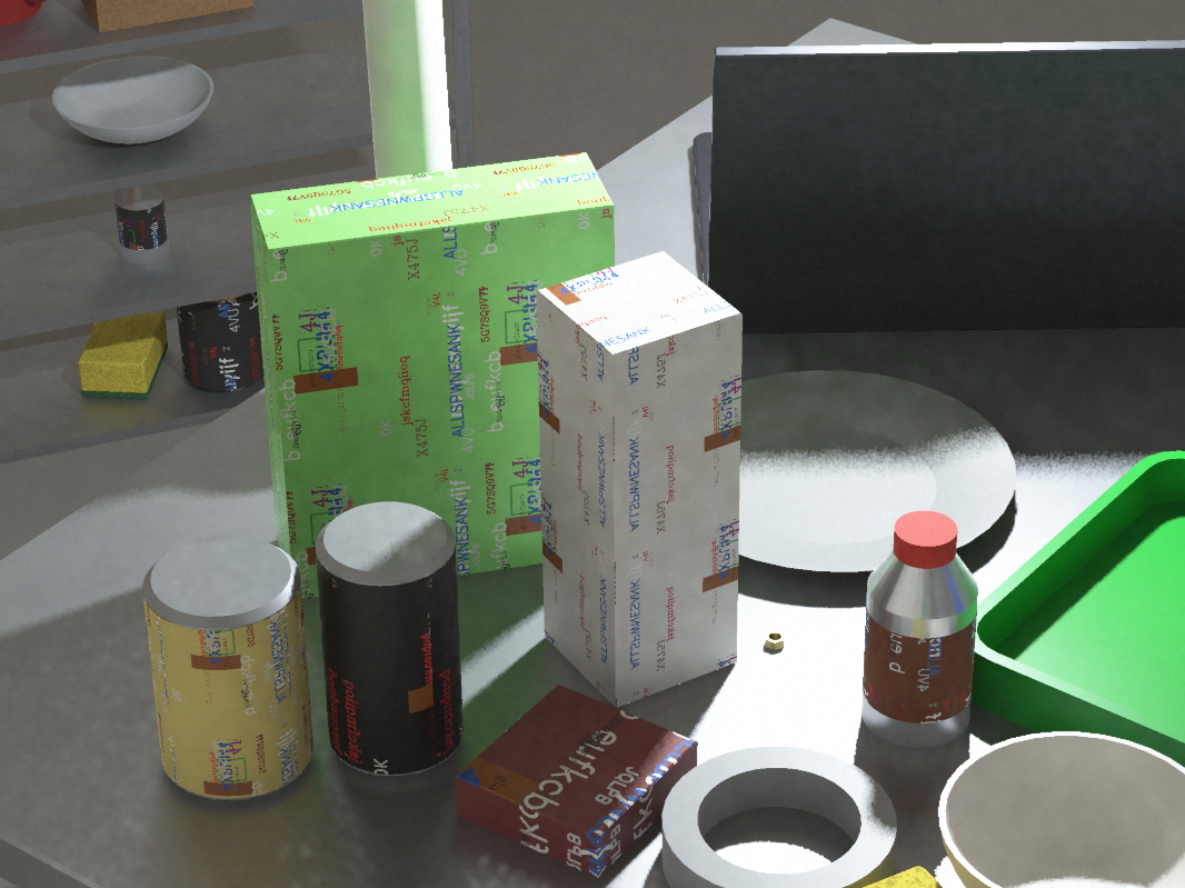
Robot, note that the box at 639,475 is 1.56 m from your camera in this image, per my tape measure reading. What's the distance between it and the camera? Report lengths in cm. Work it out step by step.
Depth = 156.0 cm, as given
Answer: 156.0 cm
